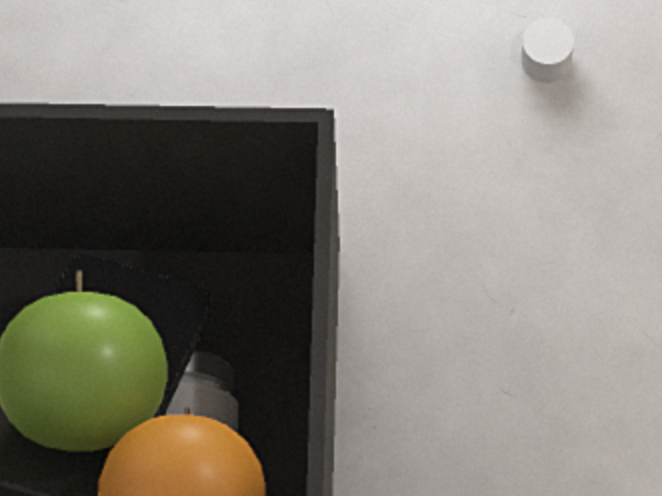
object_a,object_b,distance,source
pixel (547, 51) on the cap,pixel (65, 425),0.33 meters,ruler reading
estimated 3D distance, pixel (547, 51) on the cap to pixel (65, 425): 0.33 meters
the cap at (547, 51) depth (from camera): 1.53 meters
